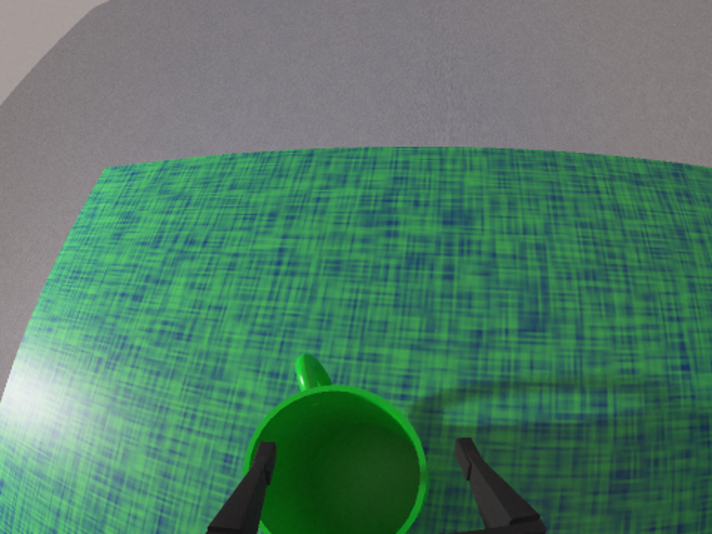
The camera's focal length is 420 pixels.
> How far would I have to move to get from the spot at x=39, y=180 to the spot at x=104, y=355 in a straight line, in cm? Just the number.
246.2
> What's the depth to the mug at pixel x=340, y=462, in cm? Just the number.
28
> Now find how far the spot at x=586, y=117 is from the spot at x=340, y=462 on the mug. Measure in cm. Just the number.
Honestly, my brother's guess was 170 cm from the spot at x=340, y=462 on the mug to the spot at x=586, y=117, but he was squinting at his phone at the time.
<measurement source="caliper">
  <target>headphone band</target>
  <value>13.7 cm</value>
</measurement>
169.5
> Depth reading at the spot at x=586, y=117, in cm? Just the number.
146.9
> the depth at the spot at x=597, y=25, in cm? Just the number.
181.8
